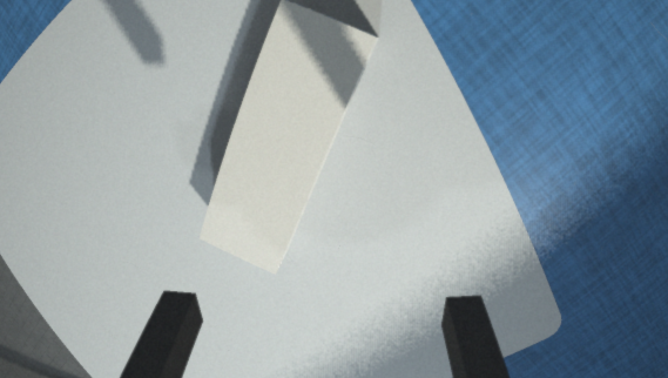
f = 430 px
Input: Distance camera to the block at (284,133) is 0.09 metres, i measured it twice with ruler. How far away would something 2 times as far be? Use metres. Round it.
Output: 0.18 metres
